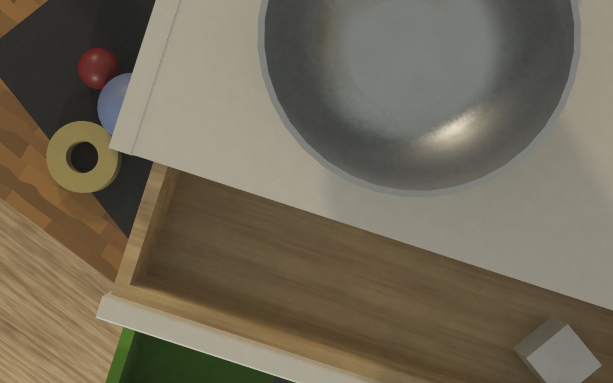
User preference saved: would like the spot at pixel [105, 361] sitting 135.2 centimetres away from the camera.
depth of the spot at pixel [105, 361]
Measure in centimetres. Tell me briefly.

It's about 154.1 centimetres away.

